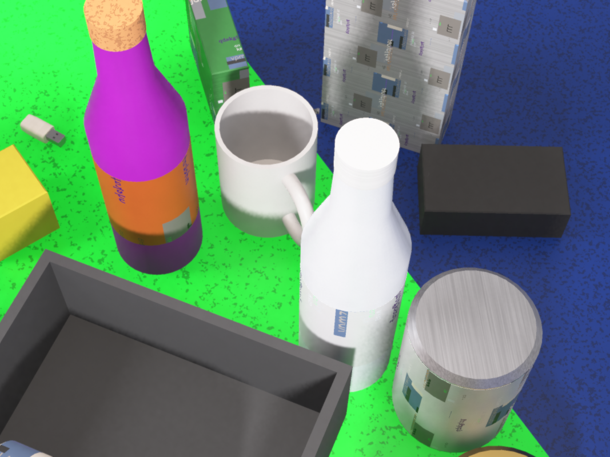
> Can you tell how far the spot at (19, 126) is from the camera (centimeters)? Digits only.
78.9
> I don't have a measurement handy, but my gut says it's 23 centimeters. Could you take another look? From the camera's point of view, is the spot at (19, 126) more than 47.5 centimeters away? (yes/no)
Yes.
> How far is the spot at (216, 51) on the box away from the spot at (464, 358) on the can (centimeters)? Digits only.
28.8
